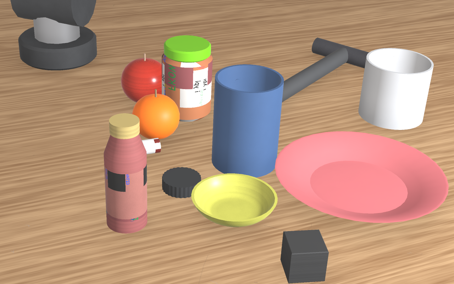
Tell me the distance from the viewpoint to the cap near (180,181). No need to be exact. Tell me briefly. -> Somewhere near 83 cm.
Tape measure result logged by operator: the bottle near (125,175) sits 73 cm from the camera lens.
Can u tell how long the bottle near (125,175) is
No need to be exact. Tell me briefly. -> It's 13 cm long.
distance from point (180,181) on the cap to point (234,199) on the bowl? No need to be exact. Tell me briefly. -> It comes to 7 cm.
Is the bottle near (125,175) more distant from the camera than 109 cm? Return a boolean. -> false
